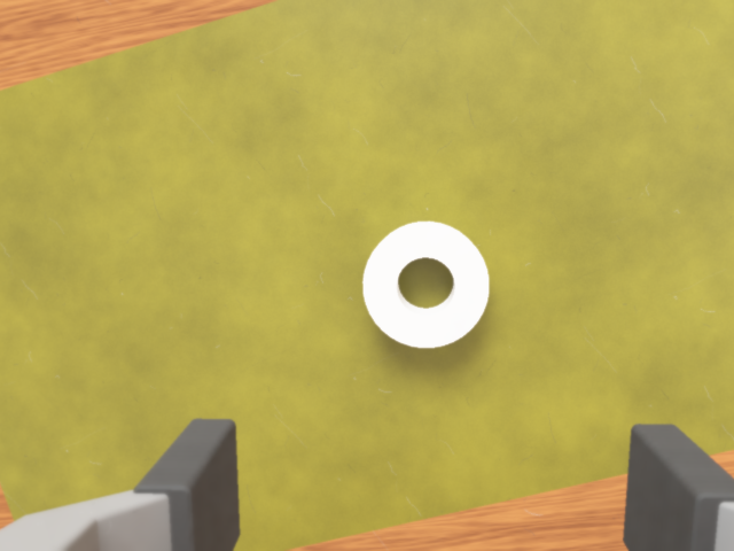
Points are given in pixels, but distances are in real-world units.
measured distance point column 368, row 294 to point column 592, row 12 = 192 mm
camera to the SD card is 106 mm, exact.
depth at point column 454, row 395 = 353 mm
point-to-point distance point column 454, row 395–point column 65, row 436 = 242 mm
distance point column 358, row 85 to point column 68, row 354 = 238 mm
